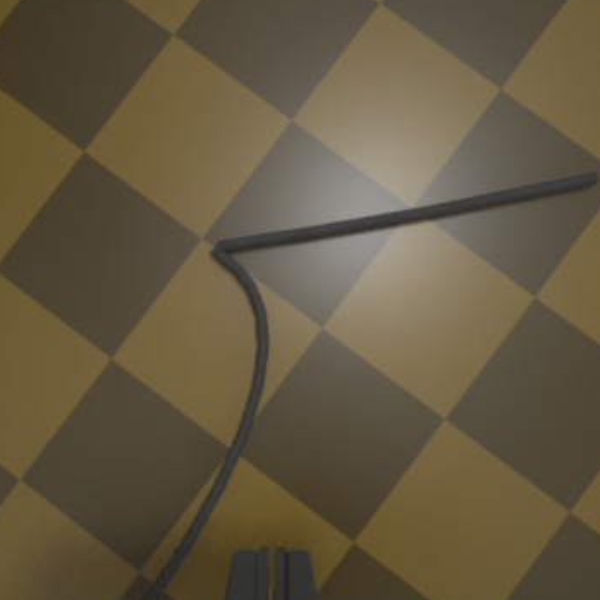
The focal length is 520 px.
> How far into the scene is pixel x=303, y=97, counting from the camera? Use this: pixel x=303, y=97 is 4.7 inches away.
4.7 inches
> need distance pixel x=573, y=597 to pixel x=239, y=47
5.4 inches
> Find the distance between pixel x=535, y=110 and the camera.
4.7 inches
